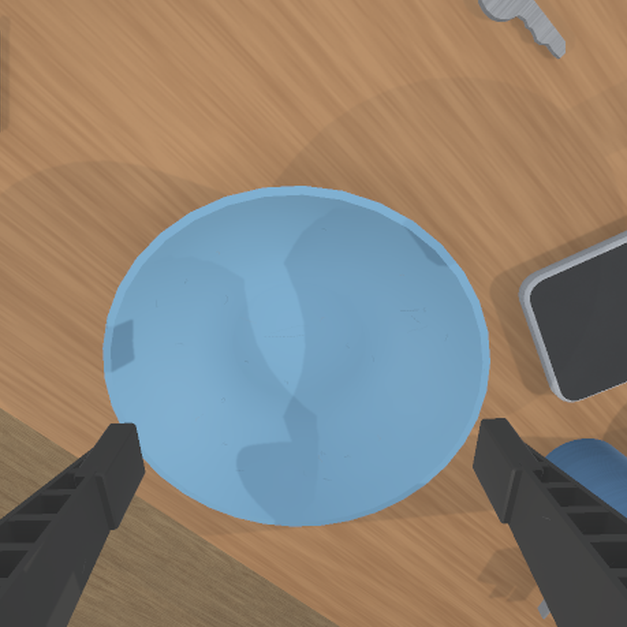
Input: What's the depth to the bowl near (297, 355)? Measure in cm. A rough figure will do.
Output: 20
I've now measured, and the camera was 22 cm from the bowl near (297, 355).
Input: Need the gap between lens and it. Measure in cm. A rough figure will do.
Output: 22
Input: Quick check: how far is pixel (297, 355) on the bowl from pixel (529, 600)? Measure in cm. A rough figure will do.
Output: 27
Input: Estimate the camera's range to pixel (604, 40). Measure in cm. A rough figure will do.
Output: 17
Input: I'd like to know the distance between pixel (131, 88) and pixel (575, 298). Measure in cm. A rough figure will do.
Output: 24
